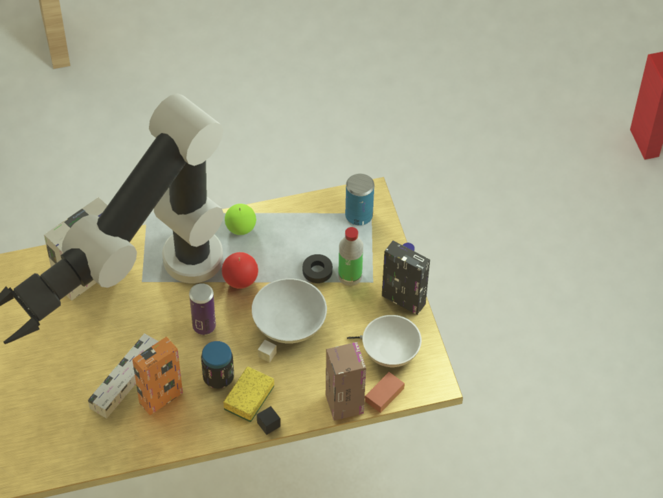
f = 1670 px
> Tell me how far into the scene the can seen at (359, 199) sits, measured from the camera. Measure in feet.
Estimated at 12.6 feet.
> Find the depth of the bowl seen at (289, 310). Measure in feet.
12.4 feet.
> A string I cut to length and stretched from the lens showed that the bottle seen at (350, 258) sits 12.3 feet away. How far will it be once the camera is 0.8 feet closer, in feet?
That comes to 11.5 feet.
